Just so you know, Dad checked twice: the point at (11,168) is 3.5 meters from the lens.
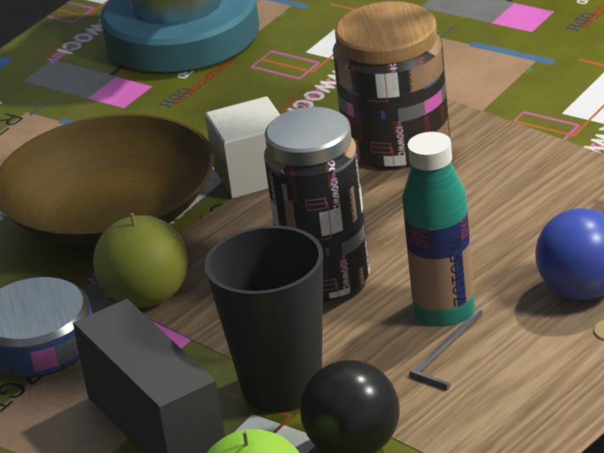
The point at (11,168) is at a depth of 3.5 meters.
